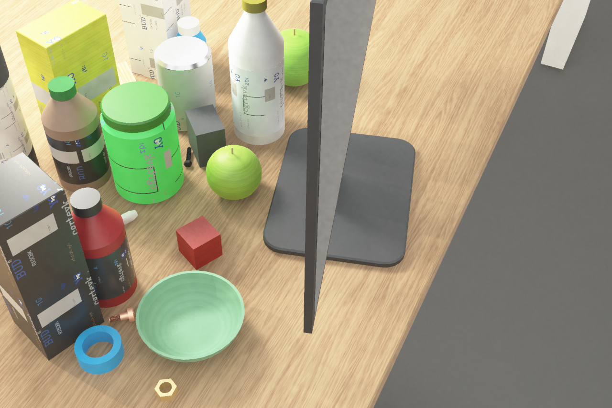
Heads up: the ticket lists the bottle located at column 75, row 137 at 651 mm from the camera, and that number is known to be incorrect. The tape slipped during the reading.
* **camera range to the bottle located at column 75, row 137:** 914 mm
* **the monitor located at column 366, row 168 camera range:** 1003 mm
